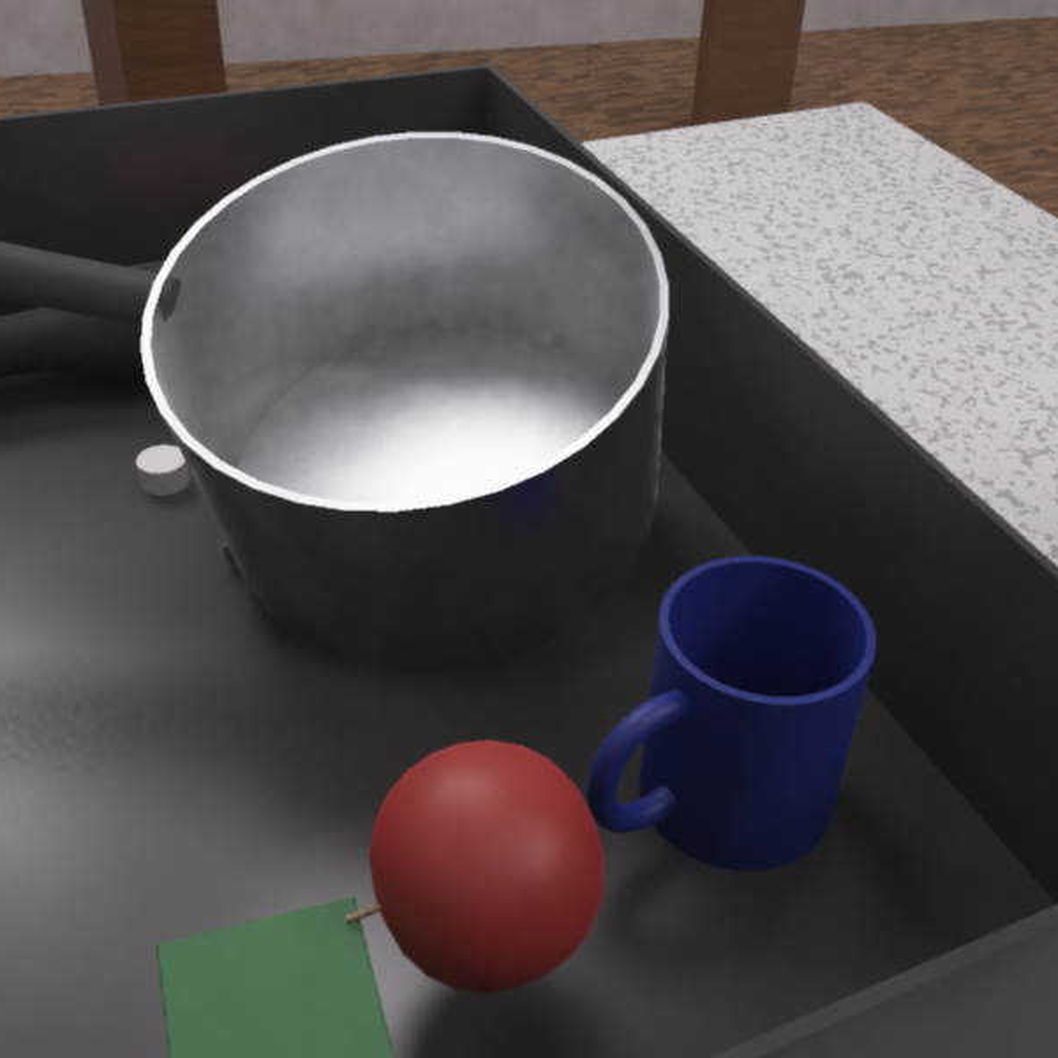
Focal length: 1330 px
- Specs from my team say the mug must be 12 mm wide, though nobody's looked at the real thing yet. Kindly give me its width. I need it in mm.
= 71
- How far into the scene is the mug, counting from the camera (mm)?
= 441
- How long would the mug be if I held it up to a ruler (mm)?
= 112
